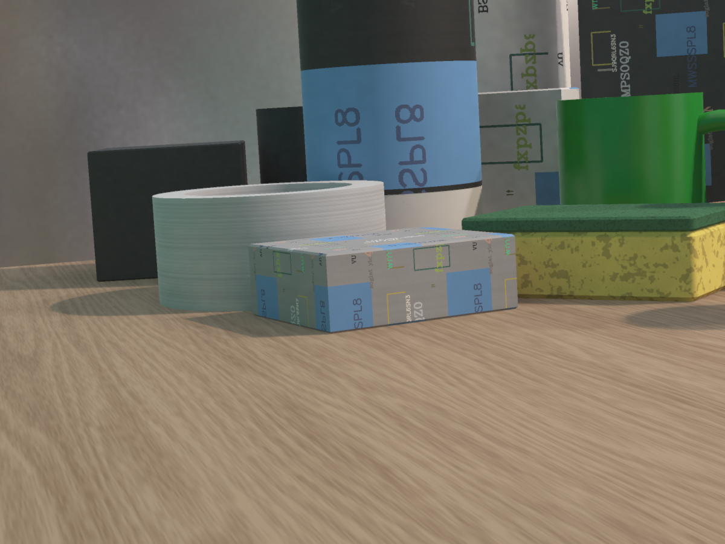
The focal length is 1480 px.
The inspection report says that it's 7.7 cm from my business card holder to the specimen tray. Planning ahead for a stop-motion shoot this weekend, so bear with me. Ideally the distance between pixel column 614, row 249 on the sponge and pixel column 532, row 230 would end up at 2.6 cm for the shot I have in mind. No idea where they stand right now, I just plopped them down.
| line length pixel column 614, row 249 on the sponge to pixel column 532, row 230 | 3.6 cm |
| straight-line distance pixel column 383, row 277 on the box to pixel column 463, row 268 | 3.5 cm |
